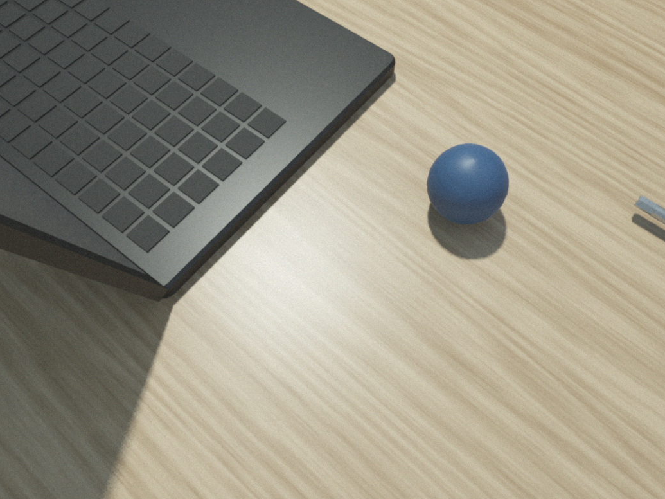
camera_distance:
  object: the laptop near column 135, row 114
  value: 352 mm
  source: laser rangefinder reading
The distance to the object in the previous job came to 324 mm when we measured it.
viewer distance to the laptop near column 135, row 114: 352 mm
